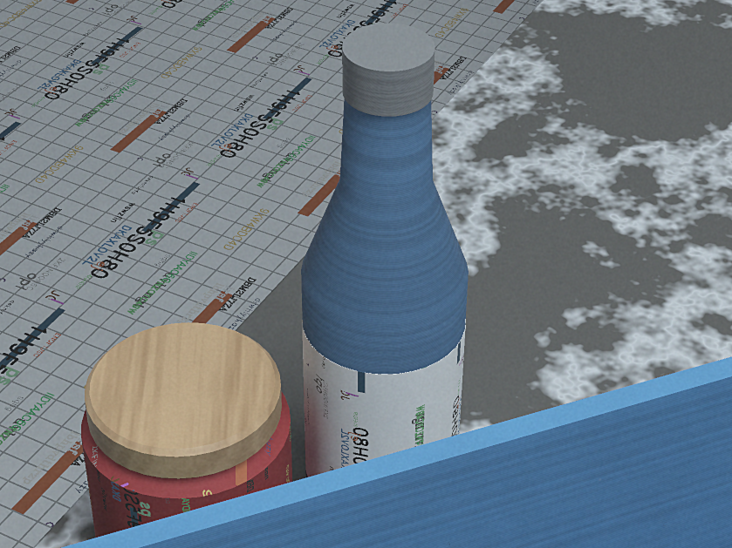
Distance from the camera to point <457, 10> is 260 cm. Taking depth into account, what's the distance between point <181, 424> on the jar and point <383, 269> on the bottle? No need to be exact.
9 cm
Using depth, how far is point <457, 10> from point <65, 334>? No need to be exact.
93 cm
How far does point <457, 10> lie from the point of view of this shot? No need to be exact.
260 cm
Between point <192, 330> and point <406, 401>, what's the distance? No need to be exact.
9 cm
